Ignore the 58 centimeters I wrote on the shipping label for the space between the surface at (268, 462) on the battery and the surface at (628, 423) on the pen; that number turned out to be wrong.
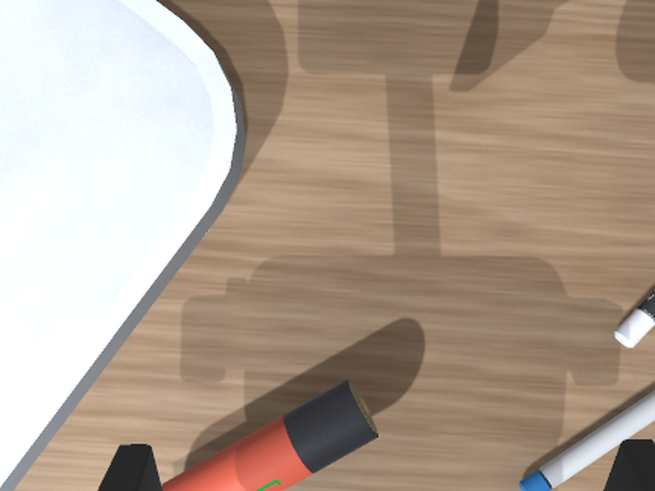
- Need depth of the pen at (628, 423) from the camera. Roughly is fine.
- 20 centimeters
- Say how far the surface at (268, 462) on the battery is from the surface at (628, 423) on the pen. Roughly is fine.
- 12 centimeters
